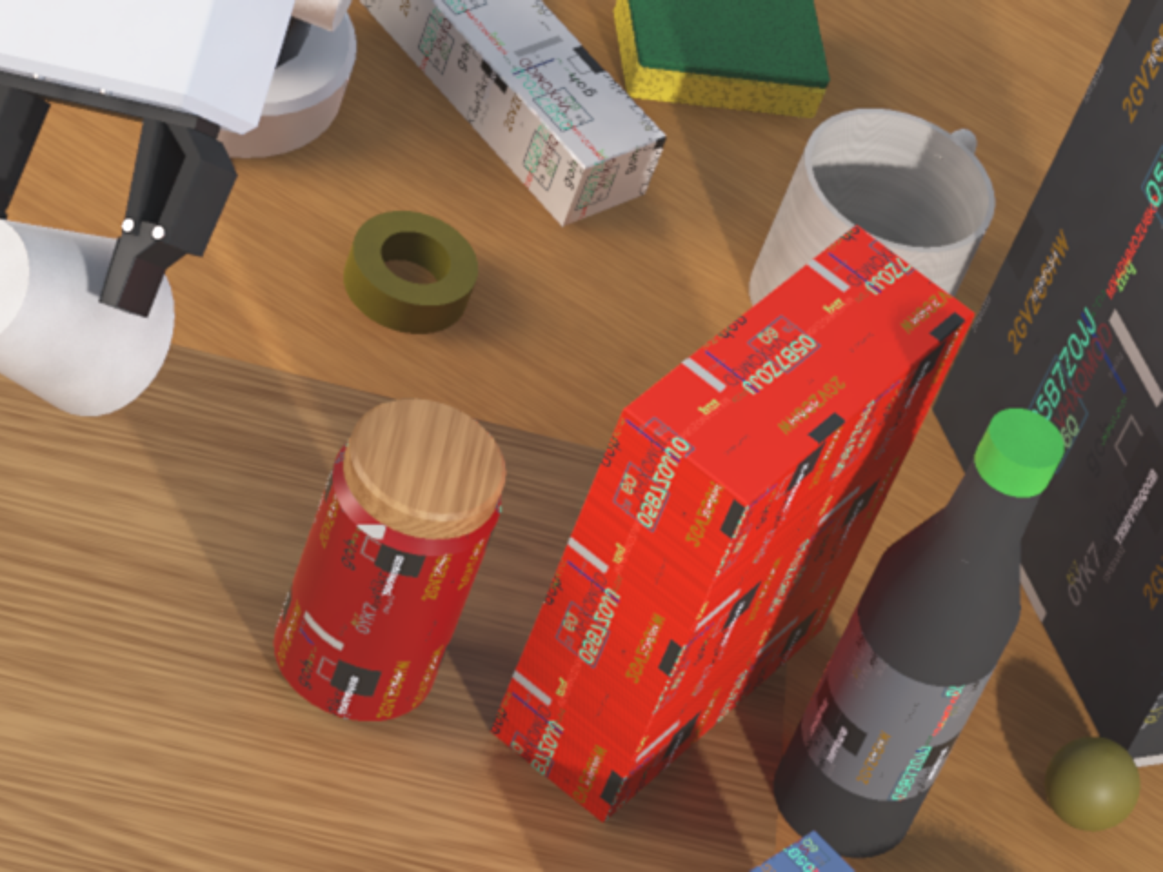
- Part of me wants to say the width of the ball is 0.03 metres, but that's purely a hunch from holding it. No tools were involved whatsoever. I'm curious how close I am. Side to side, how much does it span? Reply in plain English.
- The width of the ball is 0.04 metres.
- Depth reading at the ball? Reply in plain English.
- Relative to the camera, the ball sits at a depth of 1.96 metres.
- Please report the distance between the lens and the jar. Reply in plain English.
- Along the camera's viewing axis, the jar is 1.85 metres out.
